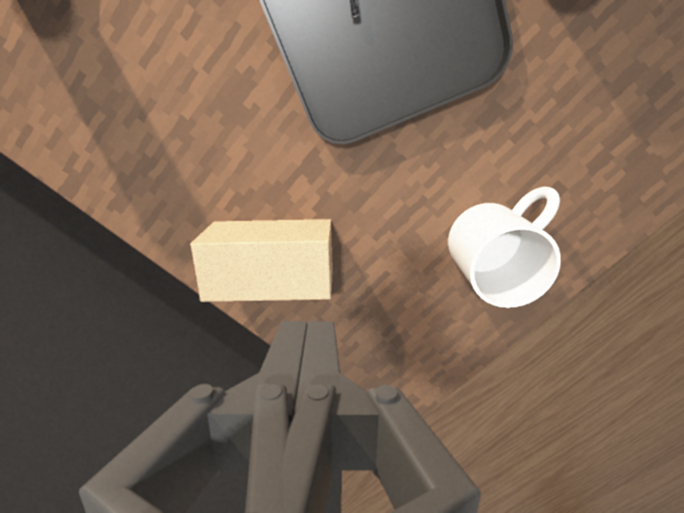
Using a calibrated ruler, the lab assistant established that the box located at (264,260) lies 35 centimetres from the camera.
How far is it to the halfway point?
17.5 centimetres
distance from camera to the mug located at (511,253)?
Approx. 41.7 centimetres
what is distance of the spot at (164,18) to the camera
Approx. 34 centimetres
